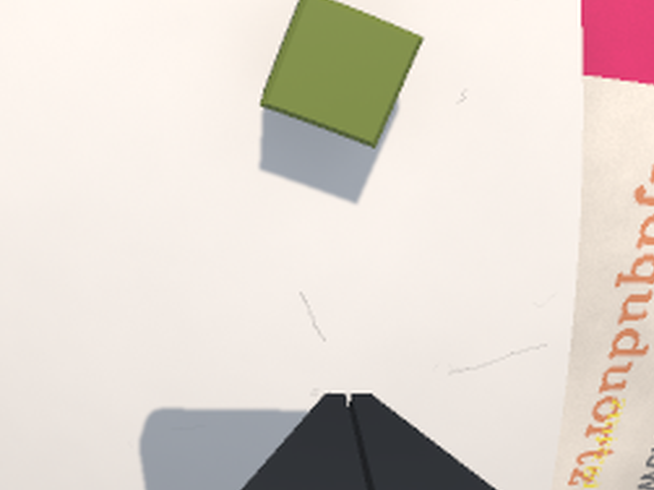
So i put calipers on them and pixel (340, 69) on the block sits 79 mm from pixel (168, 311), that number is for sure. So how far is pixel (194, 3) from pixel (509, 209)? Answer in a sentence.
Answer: In the real scene, pixel (194, 3) and pixel (509, 209) are separated by 89 mm, point to point.
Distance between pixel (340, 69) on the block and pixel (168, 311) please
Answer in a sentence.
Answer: A string stretched from pixel (340, 69) on the block to pixel (168, 311) would measure 79 mm.
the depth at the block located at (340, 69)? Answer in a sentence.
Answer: Seen from the camera, the block located at (340, 69) lies at a depth of 114 mm.
